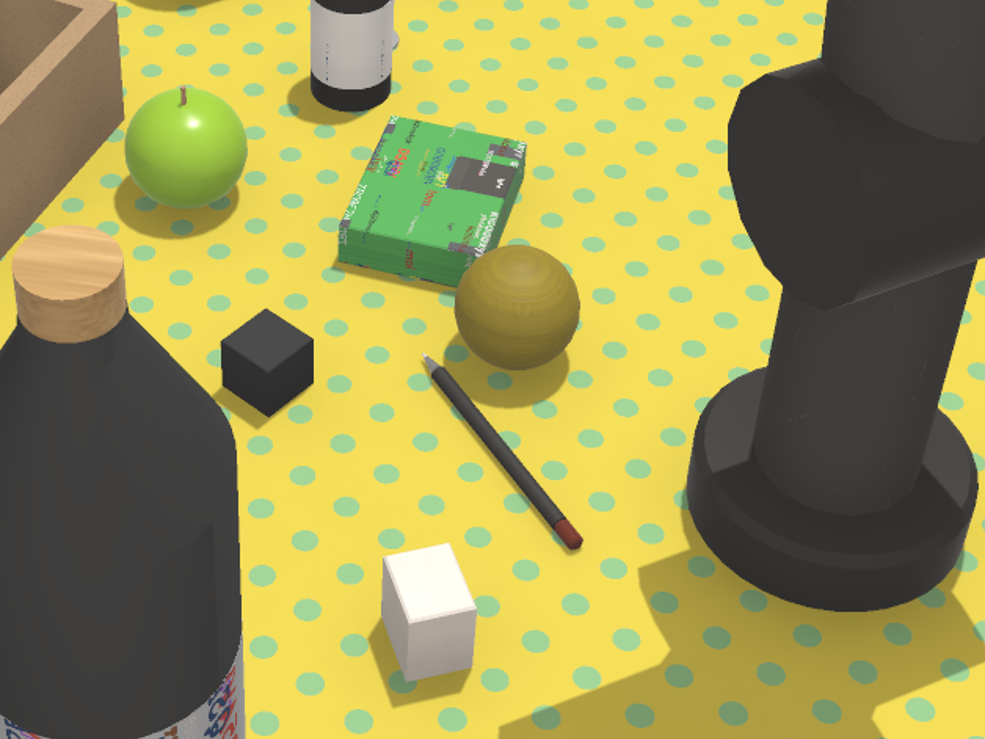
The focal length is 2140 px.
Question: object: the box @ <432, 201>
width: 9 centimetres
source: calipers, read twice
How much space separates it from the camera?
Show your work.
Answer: Real size = 9.0 cm (from the question)
Edge pixels: (357, 185), (507, 218)
Size in pixels = √((507 − 357)² + (218 − 185)²) = 154 px
Distance from the camera = focal length × real size / size in pixels = 2140 × 9.0 / 154 = 125.1 cm
